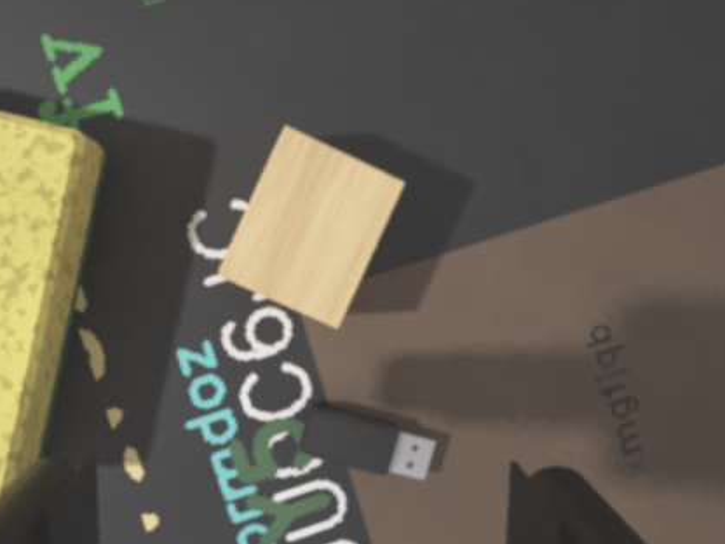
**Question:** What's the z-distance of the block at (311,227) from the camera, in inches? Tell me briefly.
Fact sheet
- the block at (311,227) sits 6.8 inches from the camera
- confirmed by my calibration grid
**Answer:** The depth is 6.8 inches.

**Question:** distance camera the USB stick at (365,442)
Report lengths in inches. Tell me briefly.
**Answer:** That's 7.8 inches.

